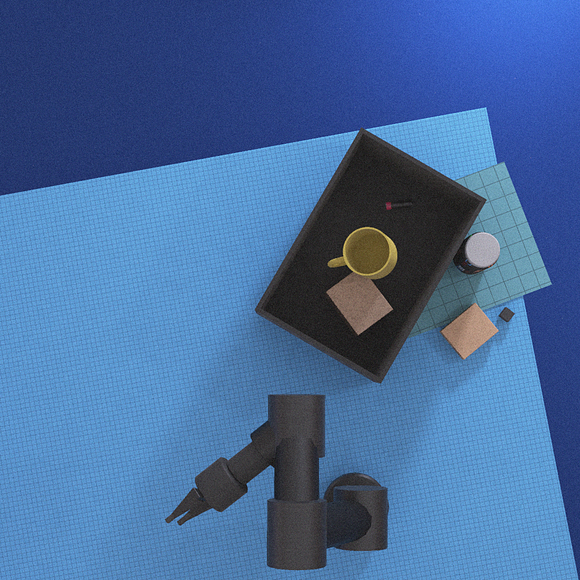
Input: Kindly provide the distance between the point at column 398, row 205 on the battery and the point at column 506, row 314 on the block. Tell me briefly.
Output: Around 29 centimeters, point to point.
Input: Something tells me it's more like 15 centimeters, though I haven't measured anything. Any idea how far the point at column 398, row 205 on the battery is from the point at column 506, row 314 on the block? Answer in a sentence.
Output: The distance is about 29 centimeters.
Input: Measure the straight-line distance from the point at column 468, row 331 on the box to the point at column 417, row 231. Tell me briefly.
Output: approx 22 centimeters
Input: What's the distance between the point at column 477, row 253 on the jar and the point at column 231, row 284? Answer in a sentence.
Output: I'd say 48 centimeters.
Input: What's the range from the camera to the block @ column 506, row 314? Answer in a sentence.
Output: That's 232 centimeters.
